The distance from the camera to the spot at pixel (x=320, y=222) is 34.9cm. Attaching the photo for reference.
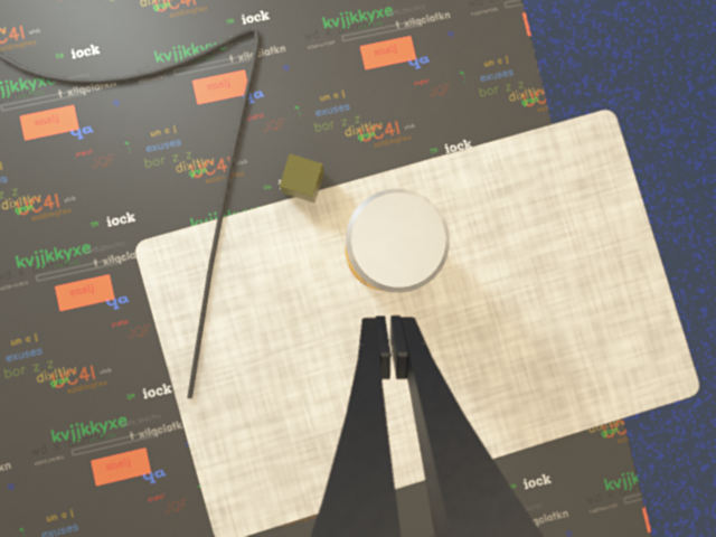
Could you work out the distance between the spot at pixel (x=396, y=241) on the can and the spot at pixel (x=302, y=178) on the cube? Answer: 10.5cm
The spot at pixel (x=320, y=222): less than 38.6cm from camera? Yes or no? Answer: yes
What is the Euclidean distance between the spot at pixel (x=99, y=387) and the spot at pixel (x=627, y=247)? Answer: 43.2cm
